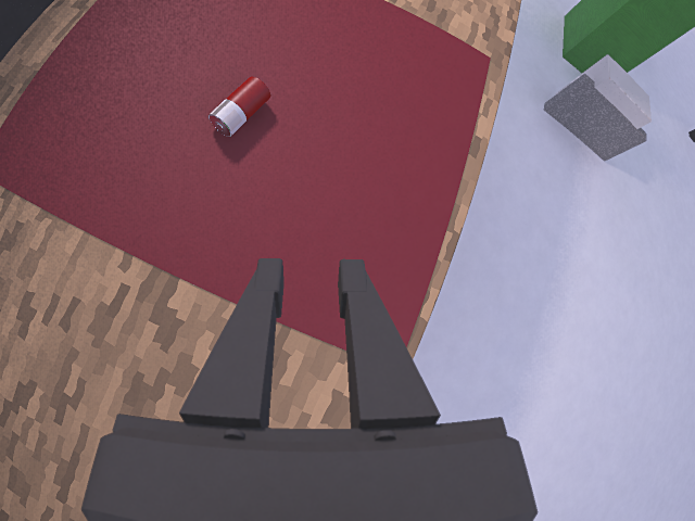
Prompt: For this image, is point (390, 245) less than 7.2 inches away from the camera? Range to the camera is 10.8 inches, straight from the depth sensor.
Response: Nope.

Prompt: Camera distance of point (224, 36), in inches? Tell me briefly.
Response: The camera is 10.6 inches from point (224, 36).

